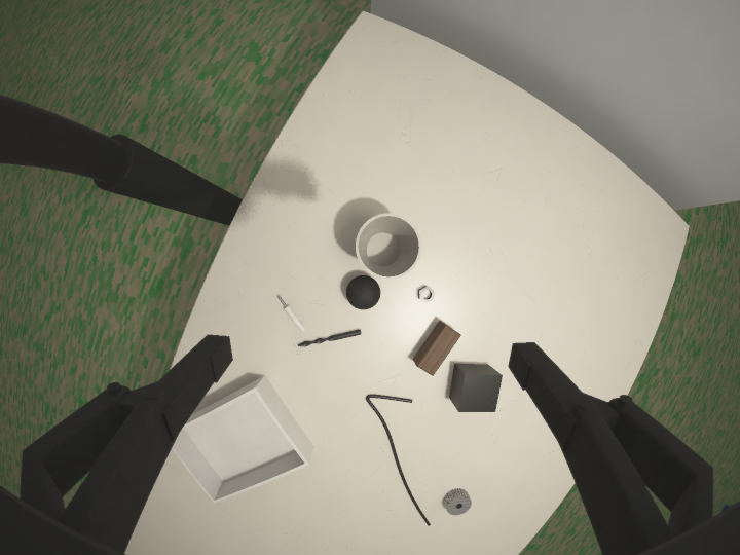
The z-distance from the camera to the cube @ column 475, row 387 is 16.4 inches.
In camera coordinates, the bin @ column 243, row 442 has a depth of 18.1 inches.
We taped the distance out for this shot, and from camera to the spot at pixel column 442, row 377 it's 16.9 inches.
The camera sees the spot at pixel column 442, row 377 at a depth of 16.9 inches.
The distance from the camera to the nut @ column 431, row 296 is 16.4 inches.
